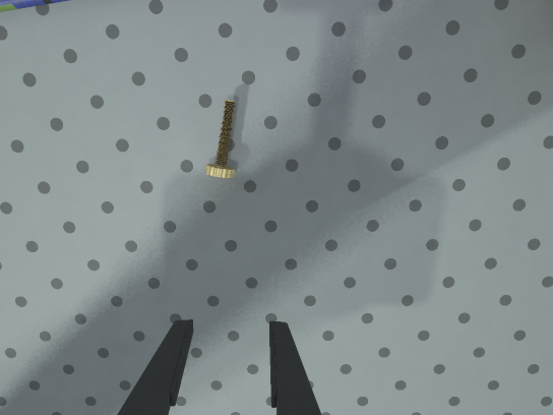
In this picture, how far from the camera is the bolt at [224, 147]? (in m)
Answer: 0.18 m
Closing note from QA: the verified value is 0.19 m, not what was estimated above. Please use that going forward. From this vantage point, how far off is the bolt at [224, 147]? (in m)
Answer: 0.19 m
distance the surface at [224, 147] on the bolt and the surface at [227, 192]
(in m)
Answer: 0.03 m
